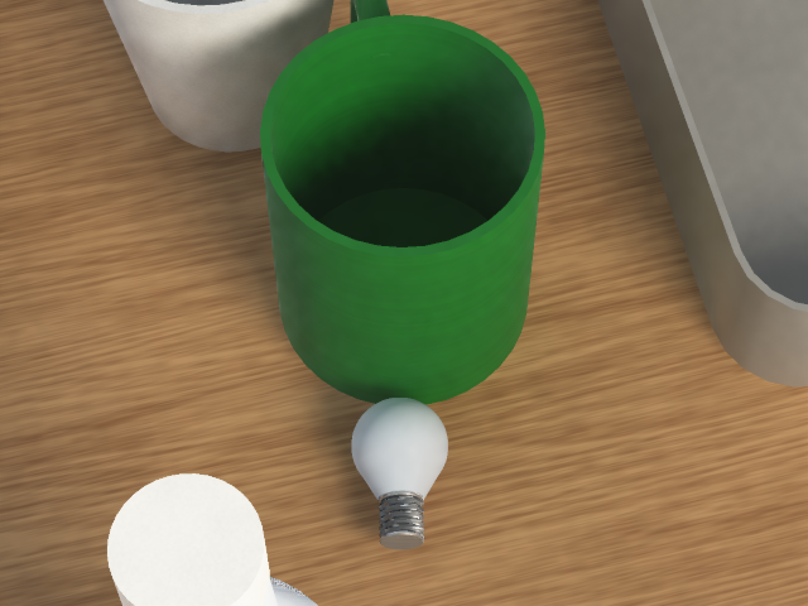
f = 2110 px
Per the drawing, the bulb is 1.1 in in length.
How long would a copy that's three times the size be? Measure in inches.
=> 3.3 in
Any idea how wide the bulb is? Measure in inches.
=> 0.7 in
